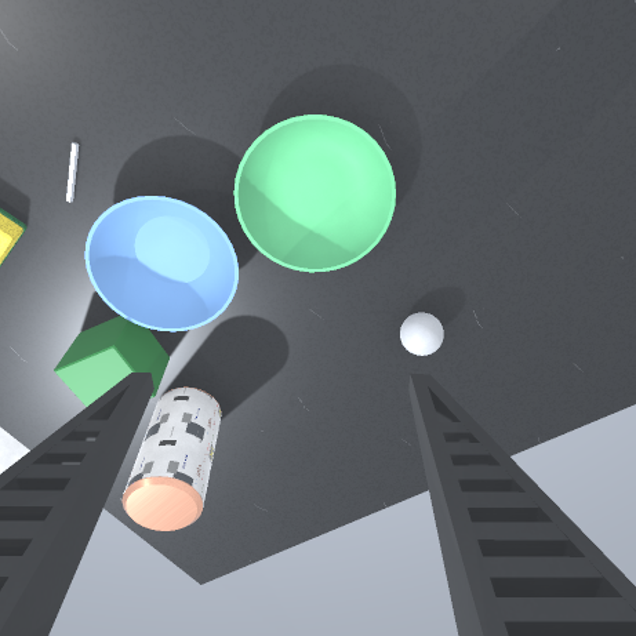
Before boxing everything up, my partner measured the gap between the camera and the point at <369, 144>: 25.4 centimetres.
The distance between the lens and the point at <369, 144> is 25.4 centimetres.
